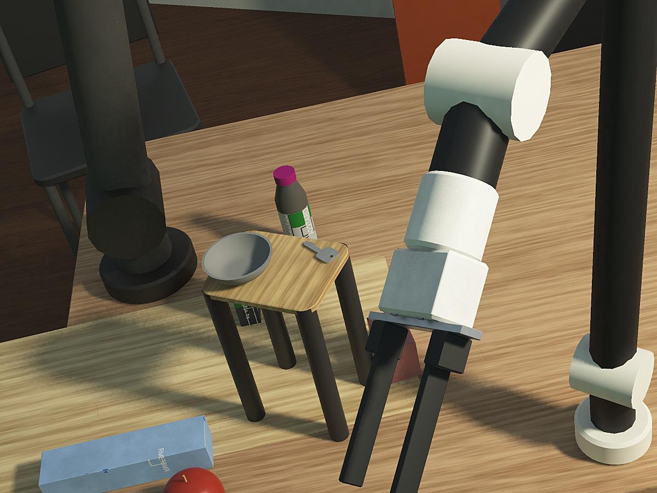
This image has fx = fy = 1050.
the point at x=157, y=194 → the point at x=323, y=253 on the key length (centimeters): 37
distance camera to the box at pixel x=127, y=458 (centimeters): 122
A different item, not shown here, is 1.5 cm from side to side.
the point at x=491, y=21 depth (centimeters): 300
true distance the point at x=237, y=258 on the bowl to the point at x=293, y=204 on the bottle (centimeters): 28
